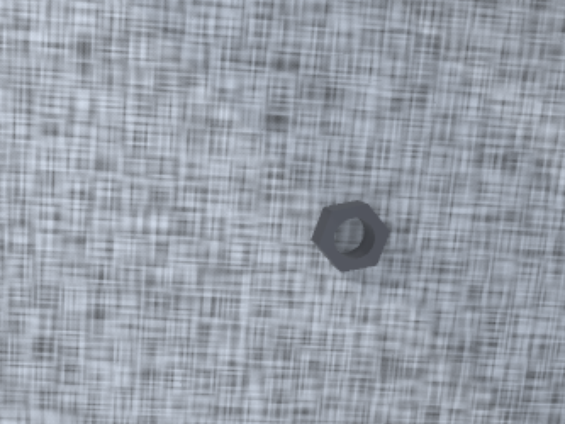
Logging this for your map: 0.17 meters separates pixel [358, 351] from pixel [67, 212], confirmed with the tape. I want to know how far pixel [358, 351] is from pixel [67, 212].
0.17 meters.
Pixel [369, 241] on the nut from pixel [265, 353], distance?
0.08 meters.
